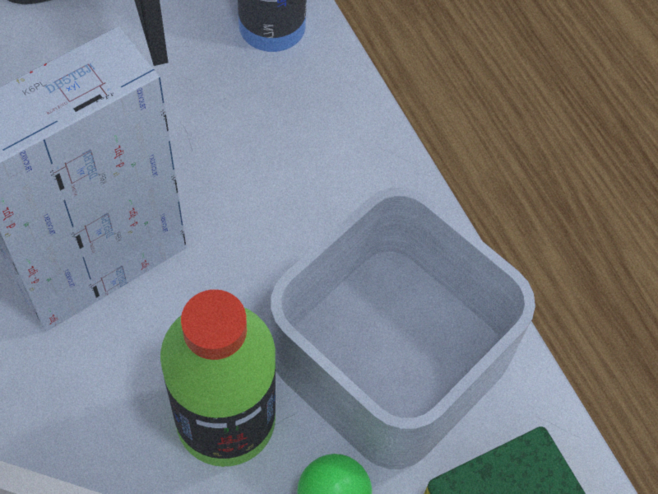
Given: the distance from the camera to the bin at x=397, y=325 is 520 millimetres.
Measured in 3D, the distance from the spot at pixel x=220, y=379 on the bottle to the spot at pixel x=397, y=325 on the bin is 129 millimetres.
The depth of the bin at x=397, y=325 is 520 millimetres.
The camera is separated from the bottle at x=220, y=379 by 414 millimetres.
